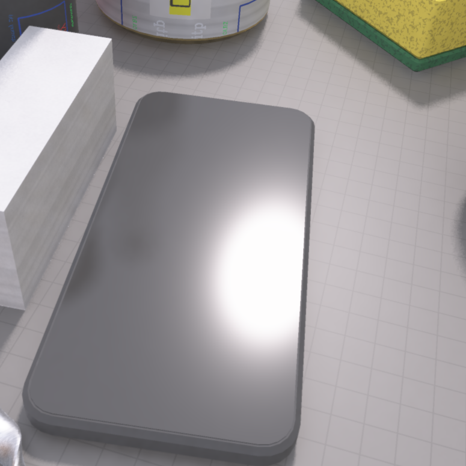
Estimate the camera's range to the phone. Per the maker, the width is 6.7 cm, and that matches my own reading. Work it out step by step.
True size = 6.7 cm (as stated)
Edges: (74, 257), (306, 292)
Size in the image = sqrt((306 - 74)**2 + (292 - 257)**2) = 235 px
Focal length ~ 670 px
Distance = focal length * true size / size in the image = 670 * 6.7 / 235 = 19.1 cm
